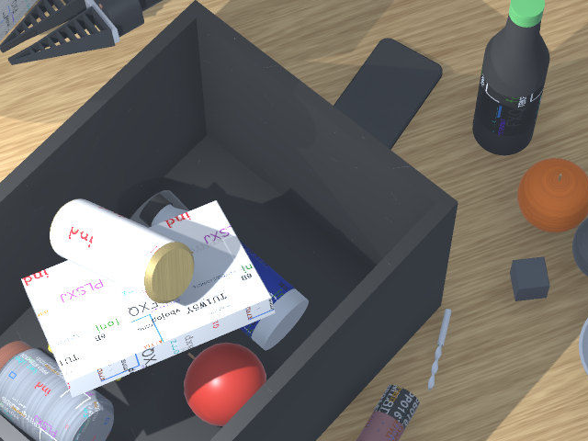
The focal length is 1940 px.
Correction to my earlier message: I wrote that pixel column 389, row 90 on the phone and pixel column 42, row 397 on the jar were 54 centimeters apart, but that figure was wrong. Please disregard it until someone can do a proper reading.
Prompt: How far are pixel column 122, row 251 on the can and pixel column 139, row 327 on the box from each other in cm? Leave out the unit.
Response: 7

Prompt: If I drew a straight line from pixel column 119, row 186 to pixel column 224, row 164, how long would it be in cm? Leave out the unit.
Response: 12

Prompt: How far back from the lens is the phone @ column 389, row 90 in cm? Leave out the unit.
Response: 192

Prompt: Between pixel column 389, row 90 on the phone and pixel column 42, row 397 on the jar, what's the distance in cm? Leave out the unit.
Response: 48

